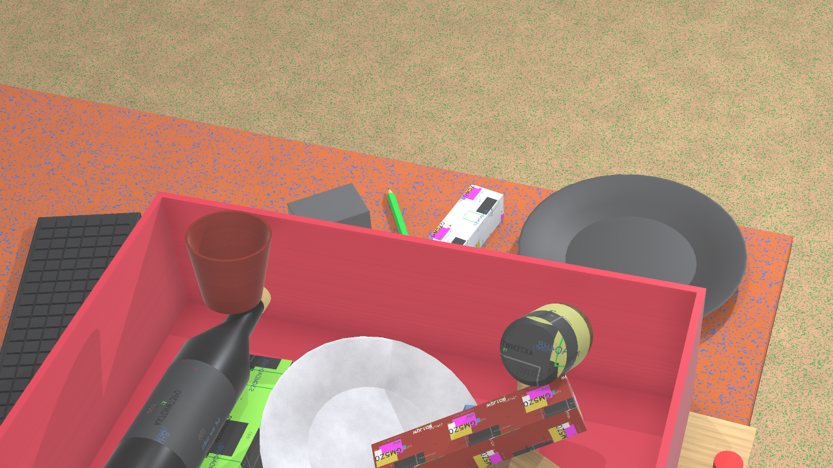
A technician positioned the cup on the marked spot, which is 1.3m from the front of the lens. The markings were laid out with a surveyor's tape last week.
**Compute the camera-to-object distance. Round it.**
1.3m

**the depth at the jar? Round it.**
1.1m

